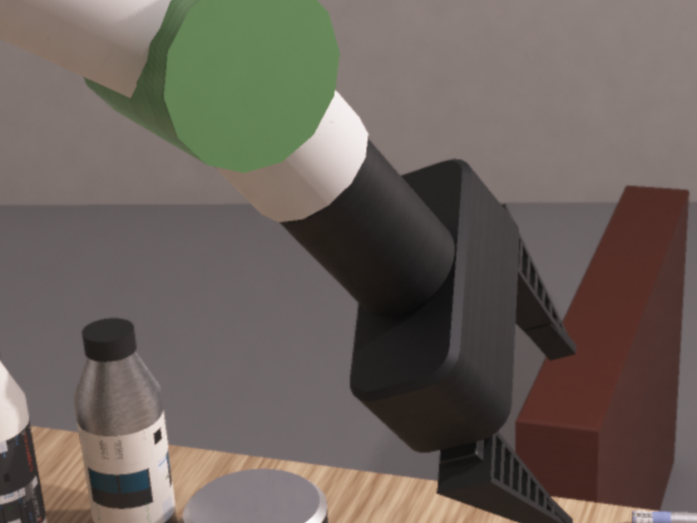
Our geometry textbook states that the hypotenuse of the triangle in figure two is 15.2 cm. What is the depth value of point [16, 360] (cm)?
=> Approx. 318.7 cm
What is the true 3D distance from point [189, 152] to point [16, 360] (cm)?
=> Approx. 272.3 cm
